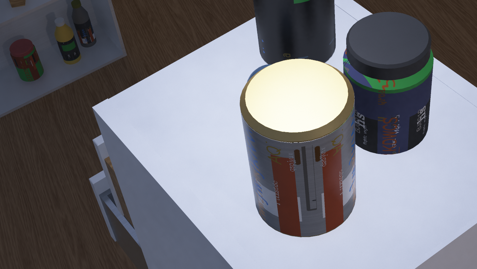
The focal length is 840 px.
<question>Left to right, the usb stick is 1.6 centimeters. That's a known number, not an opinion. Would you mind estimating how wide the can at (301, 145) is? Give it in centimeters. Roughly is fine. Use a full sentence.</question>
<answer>The can at (301, 145) measures 7 centimeters across.</answer>
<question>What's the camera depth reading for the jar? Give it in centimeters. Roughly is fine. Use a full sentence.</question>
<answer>The jar has a depth from the camera of 58 centimeters.</answer>
